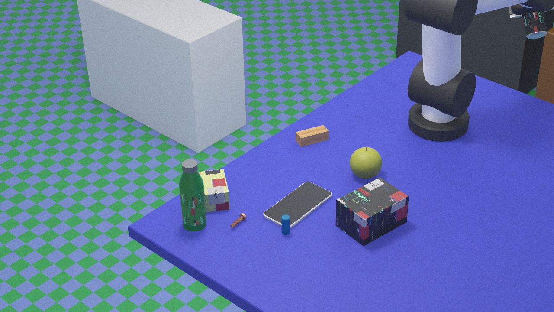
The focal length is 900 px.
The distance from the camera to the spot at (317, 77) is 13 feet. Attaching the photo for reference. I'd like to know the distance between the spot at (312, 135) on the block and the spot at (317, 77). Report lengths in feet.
Around 6 feet
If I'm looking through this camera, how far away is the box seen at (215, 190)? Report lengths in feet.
Around 6 feet
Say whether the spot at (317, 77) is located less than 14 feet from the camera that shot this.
Yes
